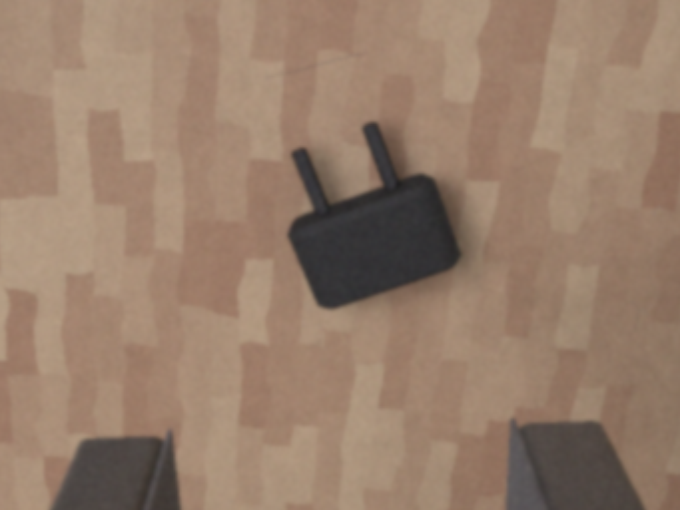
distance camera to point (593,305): 10 inches
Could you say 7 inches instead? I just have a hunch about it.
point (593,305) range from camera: 10 inches
